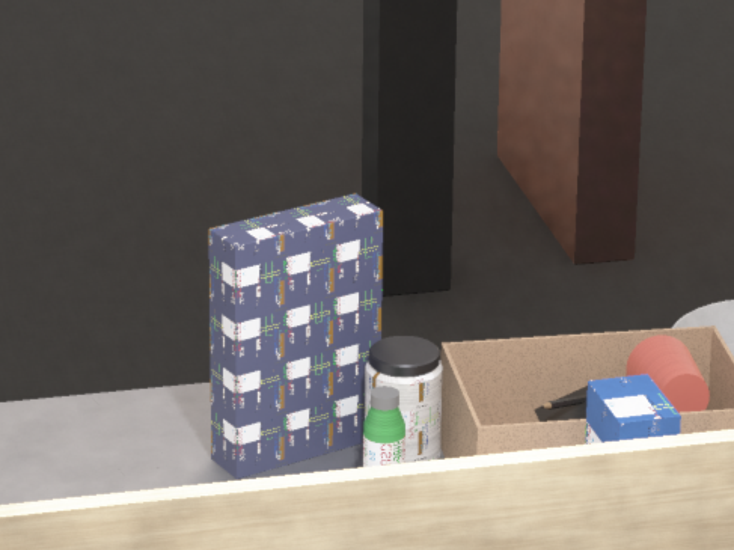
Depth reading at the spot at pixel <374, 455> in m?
approximately 3.46 meters
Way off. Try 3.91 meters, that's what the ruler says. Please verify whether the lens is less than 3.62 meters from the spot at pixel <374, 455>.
nope
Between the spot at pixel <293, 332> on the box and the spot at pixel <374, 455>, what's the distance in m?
approximately 0.18 meters
